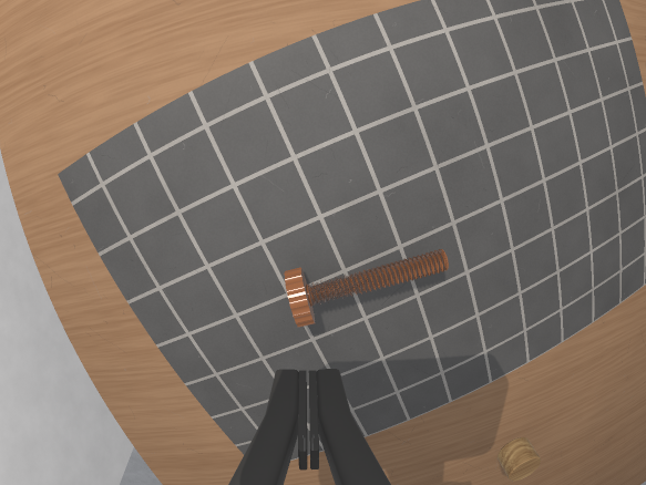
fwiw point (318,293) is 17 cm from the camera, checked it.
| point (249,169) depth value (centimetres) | 16.6 |
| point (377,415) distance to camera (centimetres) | 22.2 |
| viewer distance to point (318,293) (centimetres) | 17 |
